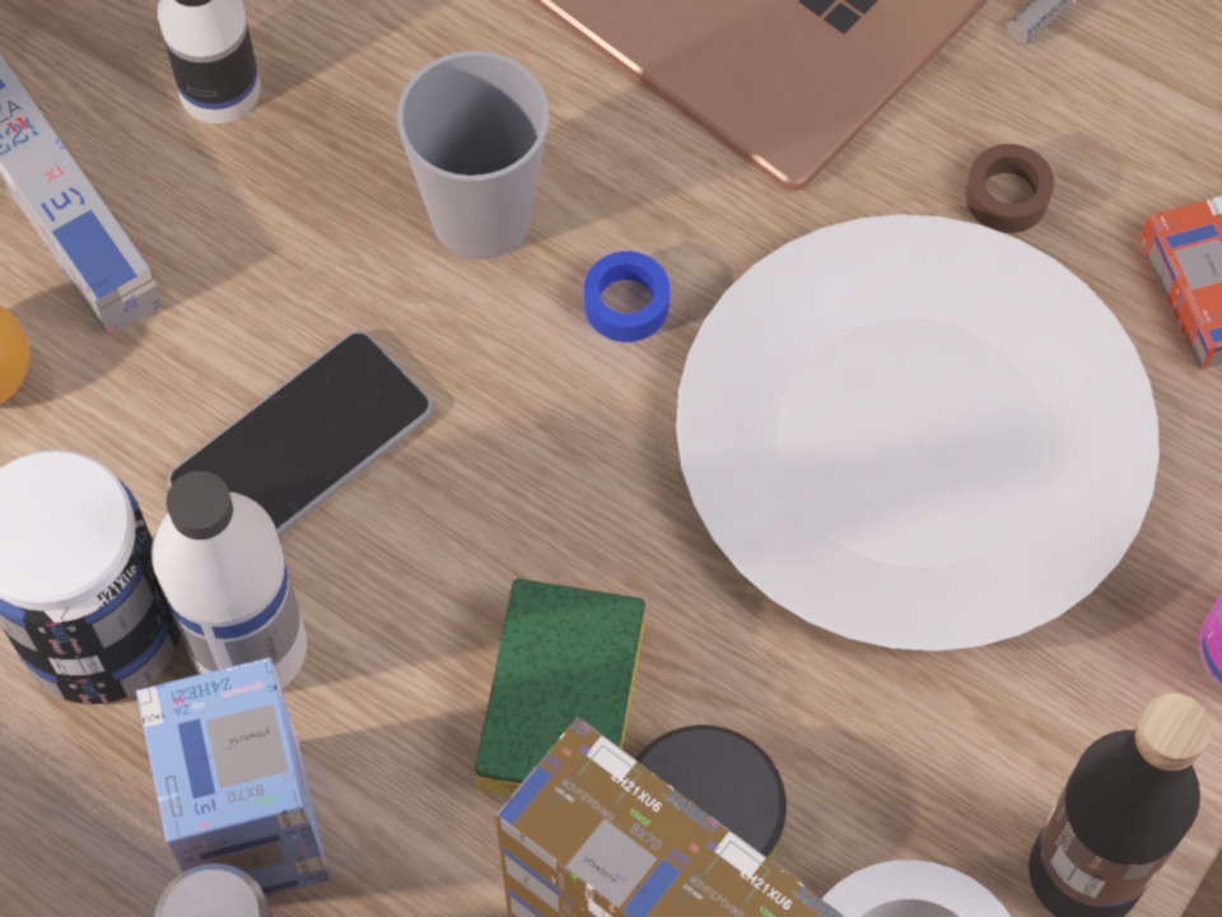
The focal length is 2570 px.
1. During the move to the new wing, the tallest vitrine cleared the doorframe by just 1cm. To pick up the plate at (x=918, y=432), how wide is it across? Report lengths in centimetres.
26
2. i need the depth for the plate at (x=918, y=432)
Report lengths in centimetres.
144
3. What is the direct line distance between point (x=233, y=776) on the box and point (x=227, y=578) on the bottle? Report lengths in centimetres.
9
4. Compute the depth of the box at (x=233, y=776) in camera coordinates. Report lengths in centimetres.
122
